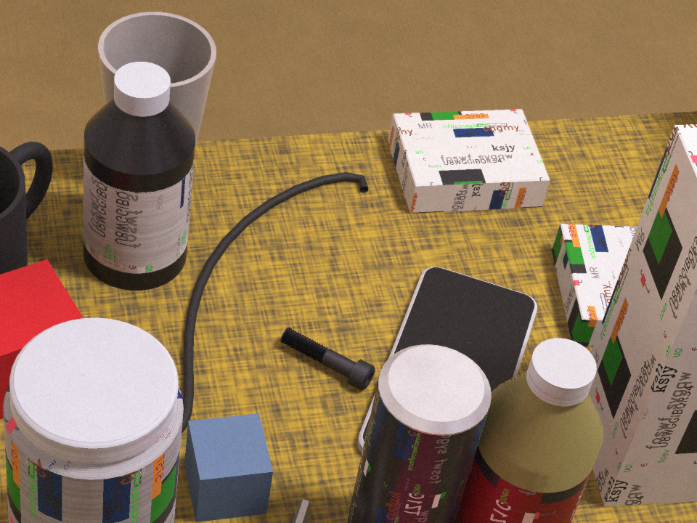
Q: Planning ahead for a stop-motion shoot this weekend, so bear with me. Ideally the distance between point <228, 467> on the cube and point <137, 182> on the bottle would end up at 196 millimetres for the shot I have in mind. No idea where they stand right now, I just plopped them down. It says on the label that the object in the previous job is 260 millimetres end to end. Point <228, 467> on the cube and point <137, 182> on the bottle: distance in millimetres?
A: About 168 millimetres, straight-line.
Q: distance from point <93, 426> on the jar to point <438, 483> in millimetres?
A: About 172 millimetres.
